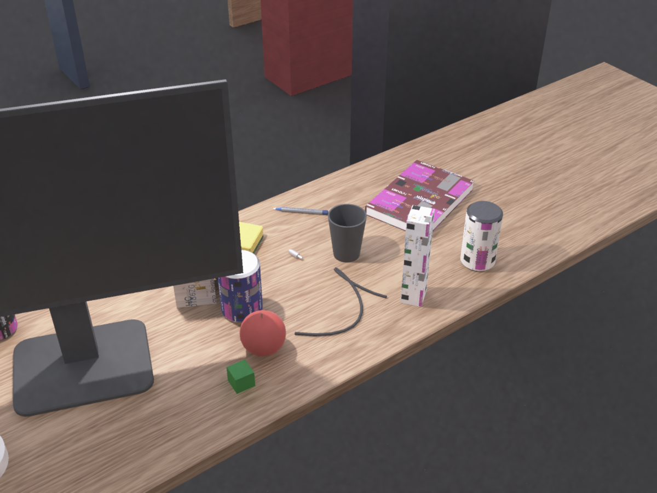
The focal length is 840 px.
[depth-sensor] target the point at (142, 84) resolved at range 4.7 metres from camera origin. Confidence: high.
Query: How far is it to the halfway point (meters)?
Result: 2.35 metres.
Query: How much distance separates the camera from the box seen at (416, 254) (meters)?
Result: 1.74 metres.
